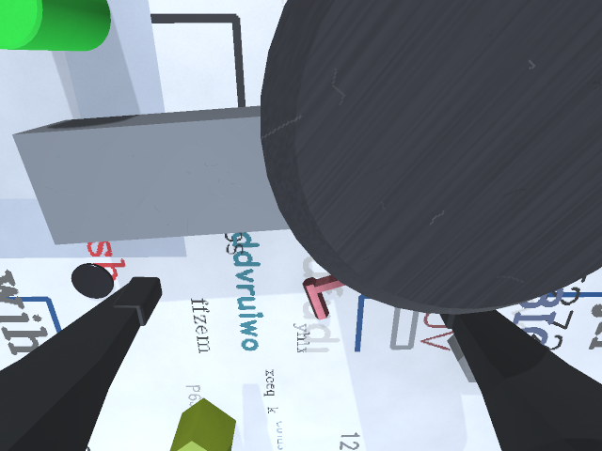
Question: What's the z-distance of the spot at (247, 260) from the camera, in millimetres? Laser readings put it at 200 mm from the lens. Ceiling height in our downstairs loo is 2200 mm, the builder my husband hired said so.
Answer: 200 mm

